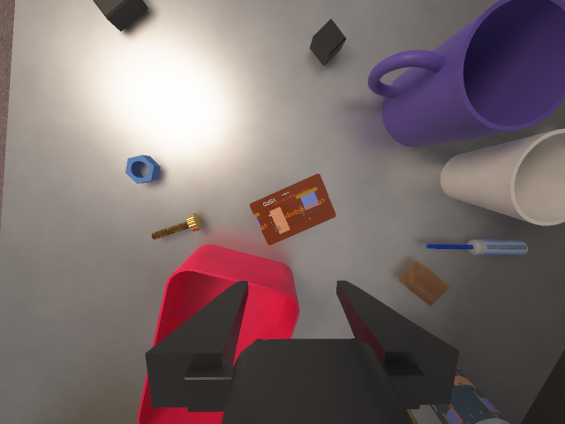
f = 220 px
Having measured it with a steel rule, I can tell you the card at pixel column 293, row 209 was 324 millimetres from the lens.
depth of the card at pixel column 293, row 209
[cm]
The range from the camera to the card at pixel column 293, row 209 is 32.4 cm.
